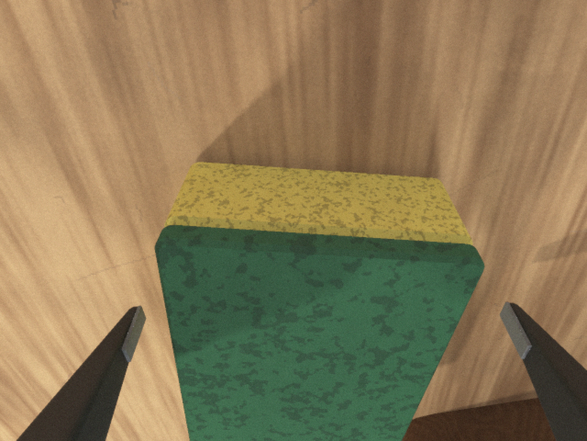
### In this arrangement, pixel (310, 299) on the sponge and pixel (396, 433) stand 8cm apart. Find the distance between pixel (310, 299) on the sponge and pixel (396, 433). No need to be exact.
8cm.

